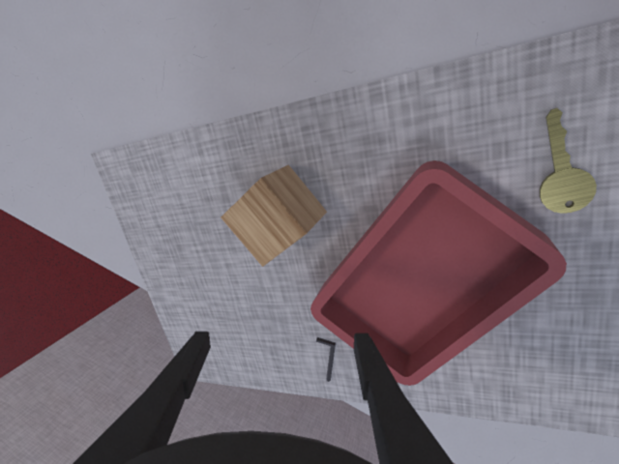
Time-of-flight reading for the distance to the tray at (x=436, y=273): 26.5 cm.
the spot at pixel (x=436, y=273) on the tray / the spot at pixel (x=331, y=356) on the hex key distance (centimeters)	14.2
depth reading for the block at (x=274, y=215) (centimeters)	24.1
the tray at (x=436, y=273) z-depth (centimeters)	26.5
